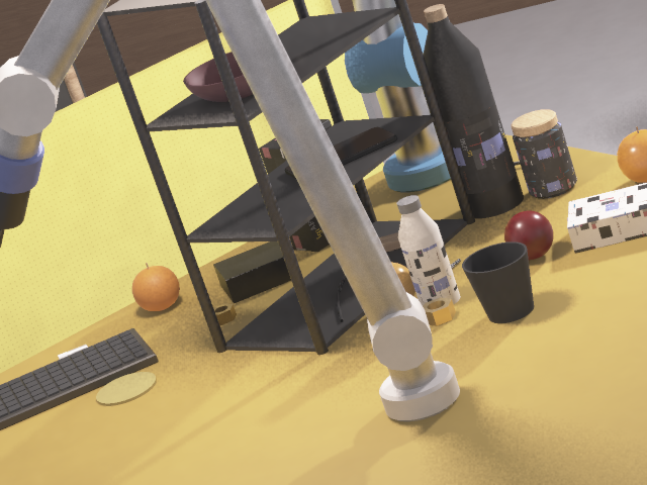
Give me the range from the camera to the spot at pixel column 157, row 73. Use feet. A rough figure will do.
12
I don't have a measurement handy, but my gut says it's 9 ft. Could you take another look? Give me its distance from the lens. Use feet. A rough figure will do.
12
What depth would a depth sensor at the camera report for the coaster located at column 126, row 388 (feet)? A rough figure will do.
10
